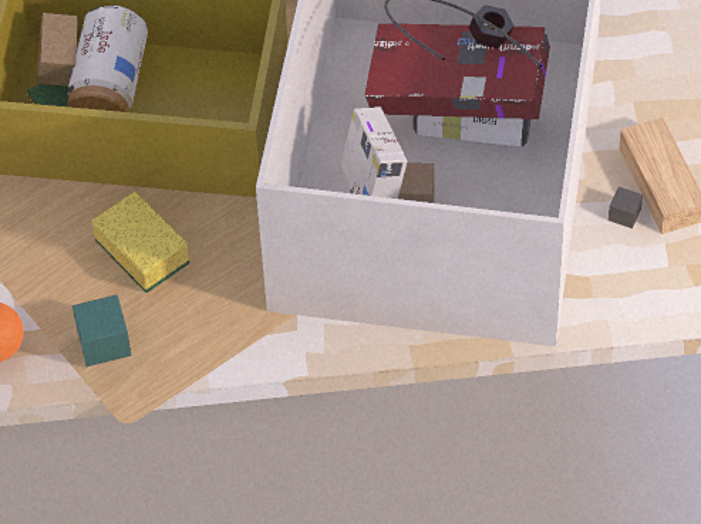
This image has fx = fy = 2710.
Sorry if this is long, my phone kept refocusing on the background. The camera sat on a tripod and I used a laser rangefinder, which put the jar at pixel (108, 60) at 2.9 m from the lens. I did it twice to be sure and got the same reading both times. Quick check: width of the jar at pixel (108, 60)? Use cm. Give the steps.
Distance: about 290.0 cm (your figure)
Opposite edges: (77, 53), (140, 66)
Span in pixels = sqrt((140 - 77)^2 + (66 - 53)^2) = 64 px
Physical span = distance * span in pixels / focal length = 290.0 * 64 / 2710 = 6.8 cm
